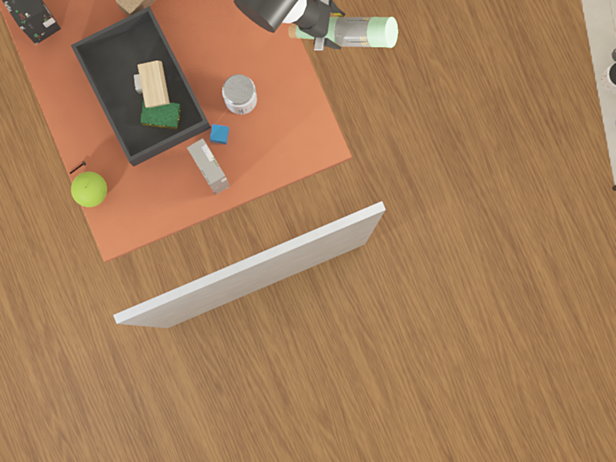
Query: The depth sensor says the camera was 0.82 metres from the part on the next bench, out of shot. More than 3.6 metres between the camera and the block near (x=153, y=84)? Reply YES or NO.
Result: NO
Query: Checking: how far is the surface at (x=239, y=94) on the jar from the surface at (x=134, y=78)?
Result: 0.26 metres
